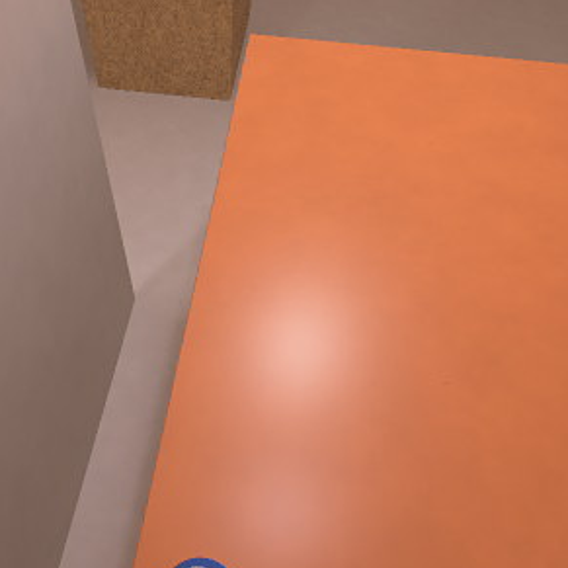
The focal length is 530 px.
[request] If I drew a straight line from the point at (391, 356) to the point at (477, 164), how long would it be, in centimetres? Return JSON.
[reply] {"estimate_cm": 34.6}
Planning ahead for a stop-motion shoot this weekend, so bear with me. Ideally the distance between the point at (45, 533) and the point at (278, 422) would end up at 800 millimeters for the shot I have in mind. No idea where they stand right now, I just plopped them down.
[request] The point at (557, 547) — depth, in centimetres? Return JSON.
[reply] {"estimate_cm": 46}
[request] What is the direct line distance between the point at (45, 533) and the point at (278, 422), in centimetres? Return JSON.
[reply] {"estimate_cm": 73.7}
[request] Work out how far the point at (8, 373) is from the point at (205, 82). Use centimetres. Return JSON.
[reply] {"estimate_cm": 160.5}
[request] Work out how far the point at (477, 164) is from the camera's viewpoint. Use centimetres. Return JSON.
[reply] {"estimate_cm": 78.9}
